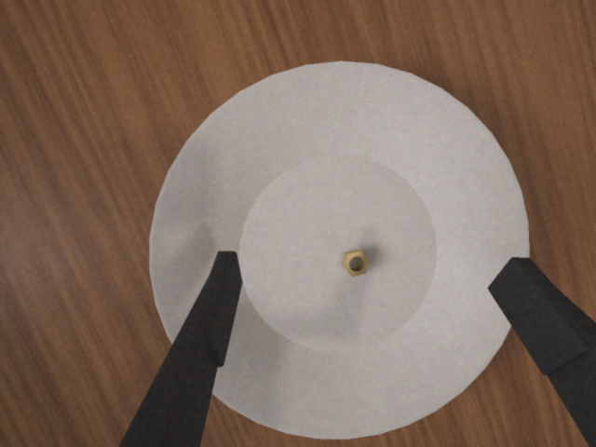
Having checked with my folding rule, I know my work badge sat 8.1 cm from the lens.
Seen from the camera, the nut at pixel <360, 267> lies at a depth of 17.9 cm.
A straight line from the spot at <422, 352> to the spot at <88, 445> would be 25.3 cm long.
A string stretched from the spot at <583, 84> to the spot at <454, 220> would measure 13.5 cm.
